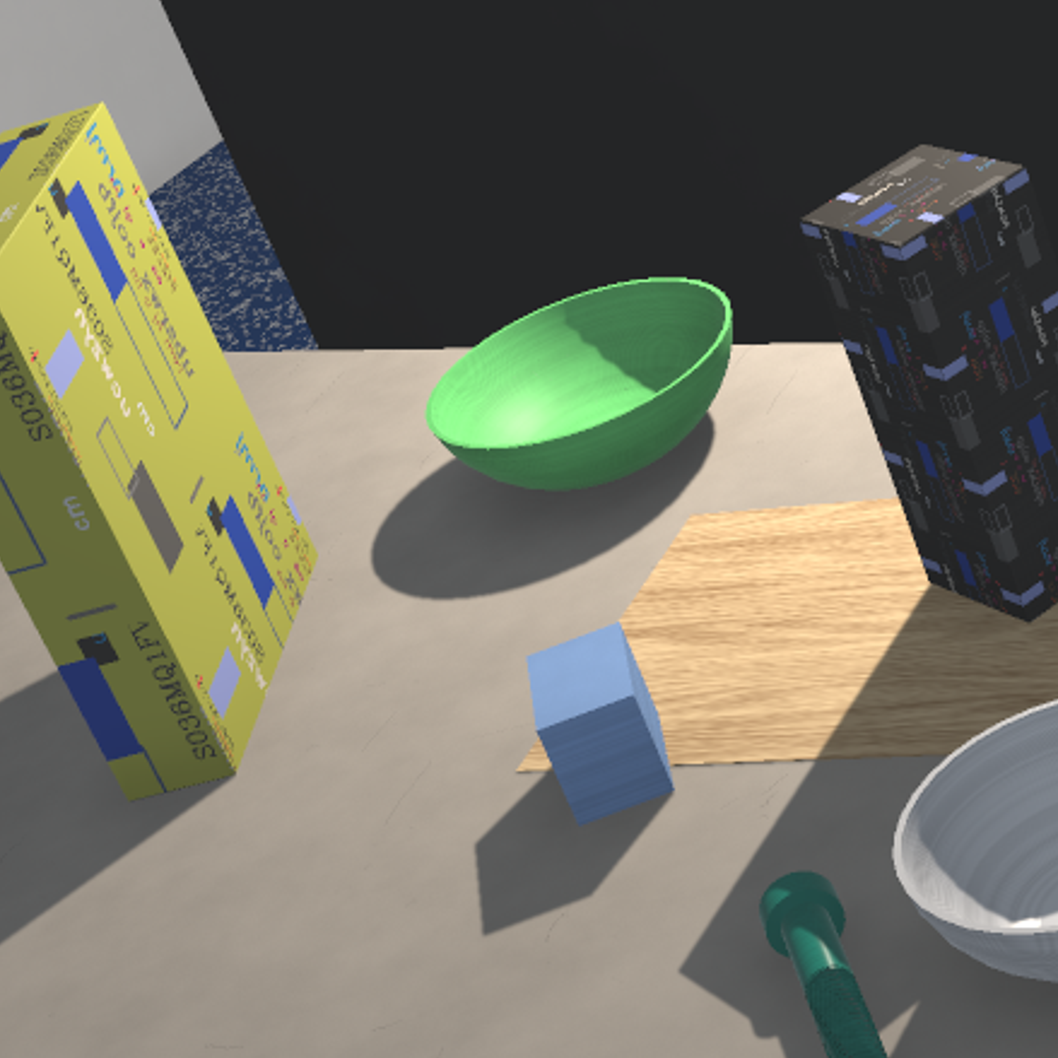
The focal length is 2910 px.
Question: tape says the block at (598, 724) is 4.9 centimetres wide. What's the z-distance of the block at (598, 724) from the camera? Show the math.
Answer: True size ≈ 4.9 cm (your figure)
Endpoints: (542, 745), (652, 703)
Apparent size = √((652 - 542)² + (745 - 703)²) = 118 px
Depth = focal length · true size / apparent size = 2910 · 4.9 / 118 = 120.8 cm
